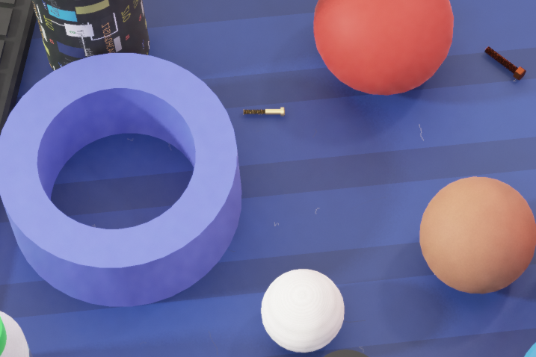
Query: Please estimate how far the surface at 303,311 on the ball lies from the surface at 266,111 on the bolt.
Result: Approx. 13.1 centimetres
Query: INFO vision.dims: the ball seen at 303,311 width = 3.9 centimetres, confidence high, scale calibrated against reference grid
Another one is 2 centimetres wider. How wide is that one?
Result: 5.9 centimetres
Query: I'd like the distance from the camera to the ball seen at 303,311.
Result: Approx. 94.1 centimetres
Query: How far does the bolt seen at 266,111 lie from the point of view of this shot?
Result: Approx. 102.7 centimetres
